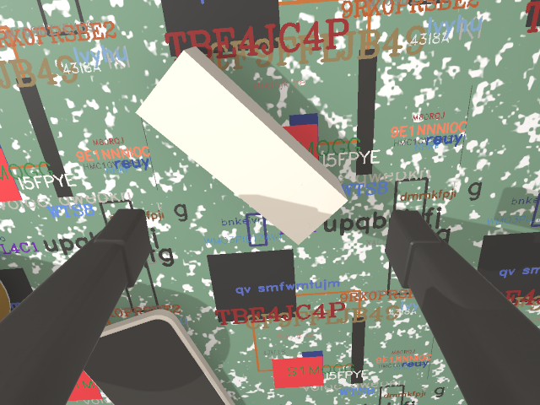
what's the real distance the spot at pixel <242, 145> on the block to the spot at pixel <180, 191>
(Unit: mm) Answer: 55
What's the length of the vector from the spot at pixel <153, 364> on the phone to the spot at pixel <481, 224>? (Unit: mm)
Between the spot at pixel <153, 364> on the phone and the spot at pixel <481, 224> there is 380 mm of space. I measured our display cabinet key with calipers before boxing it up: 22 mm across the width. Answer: 380
